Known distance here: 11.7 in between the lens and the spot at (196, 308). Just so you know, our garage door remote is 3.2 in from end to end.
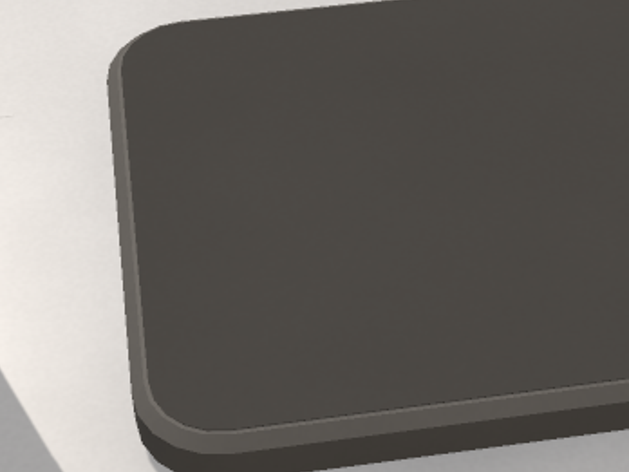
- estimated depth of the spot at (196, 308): 11.7 in
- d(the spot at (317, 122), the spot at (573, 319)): 2.2 in
